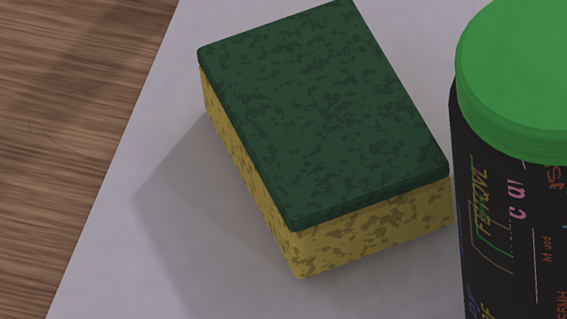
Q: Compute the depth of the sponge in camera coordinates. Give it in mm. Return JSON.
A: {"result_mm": 1100}
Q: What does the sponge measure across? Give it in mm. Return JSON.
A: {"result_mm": 61}
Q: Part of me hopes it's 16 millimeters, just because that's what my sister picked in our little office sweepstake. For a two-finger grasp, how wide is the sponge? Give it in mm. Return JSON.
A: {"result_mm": 61}
